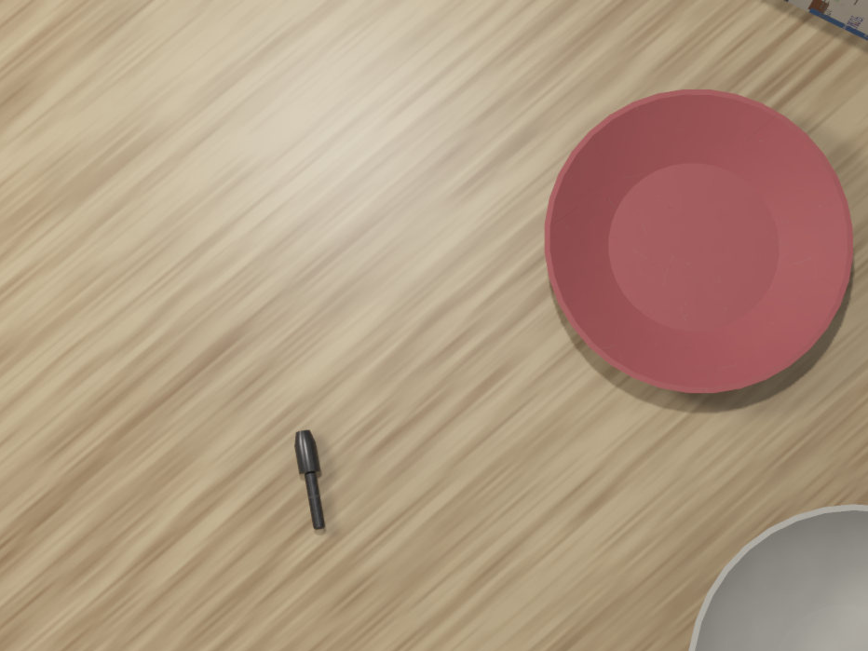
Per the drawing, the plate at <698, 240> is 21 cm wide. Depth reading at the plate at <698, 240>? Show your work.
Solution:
Actual span = 21.0 cm (as stated)
Opposite edges: (544, 241), (852, 241)
Apparent span = 852 - 544 = 308 px
Focal length: about 1960 px
Depth = focal length * actual span / apparent span = 1960 * 21.0 / 308 = 133.6 cm
